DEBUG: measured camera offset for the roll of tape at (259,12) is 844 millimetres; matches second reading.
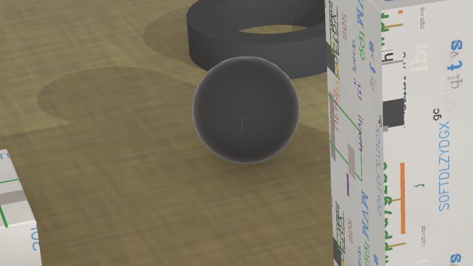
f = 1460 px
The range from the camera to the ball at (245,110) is 656 millimetres.
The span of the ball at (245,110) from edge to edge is 49 millimetres.
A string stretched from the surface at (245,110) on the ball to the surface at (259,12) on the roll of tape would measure 196 millimetres.
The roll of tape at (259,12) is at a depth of 844 millimetres.
